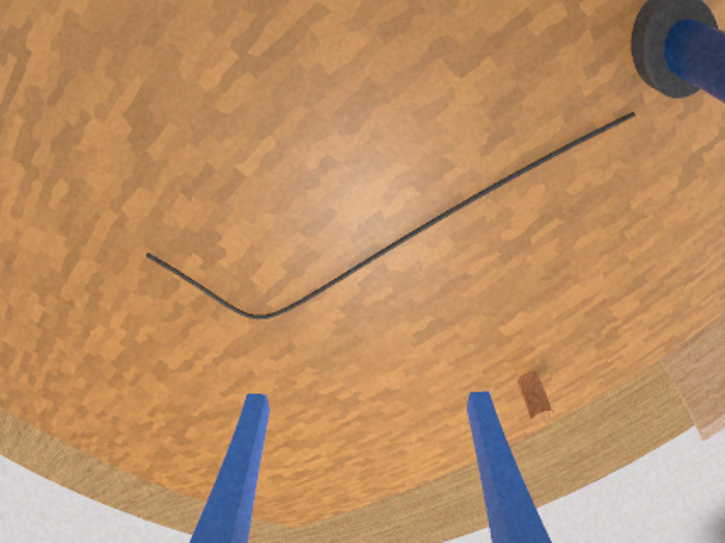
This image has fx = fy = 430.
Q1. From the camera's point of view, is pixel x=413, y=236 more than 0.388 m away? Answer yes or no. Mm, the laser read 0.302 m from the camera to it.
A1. No.

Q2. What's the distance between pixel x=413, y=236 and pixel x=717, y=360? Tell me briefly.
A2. Straight line: 1.878 m.

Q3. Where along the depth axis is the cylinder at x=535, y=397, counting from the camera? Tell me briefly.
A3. That's 0.399 m.

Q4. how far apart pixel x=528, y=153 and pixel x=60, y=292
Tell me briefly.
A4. It comes to 0.392 m.

